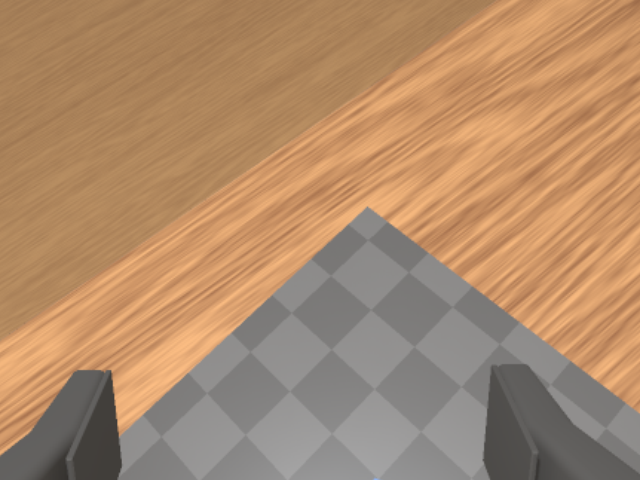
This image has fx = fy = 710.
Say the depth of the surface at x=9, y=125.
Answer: ~146.8 centimeters.
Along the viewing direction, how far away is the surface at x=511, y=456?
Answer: ~11 centimeters.
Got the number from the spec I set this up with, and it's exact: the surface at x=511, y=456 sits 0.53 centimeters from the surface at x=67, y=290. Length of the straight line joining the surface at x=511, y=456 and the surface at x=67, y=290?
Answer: 0.53 centimeters can't be right. It looks like about 124.1 centimeters.
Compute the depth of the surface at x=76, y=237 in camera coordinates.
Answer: ~131 centimeters.
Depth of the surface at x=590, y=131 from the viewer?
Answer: ~51.7 centimeters.
